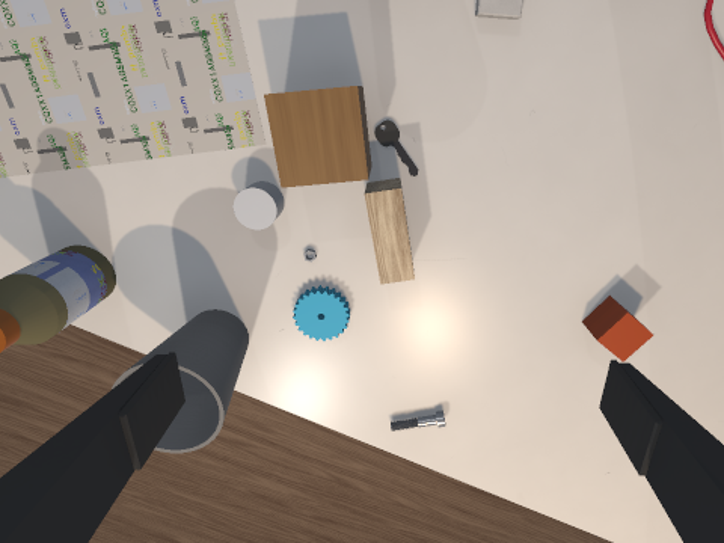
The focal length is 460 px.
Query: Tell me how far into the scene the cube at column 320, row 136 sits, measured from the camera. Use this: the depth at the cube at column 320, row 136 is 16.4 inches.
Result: The depth of the cube at column 320, row 136 is 16.4 inches.
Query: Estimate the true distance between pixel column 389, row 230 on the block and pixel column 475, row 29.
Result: A straight line from pixel column 389, row 230 on the block to pixel column 475, row 29 would be 8.5 inches long.
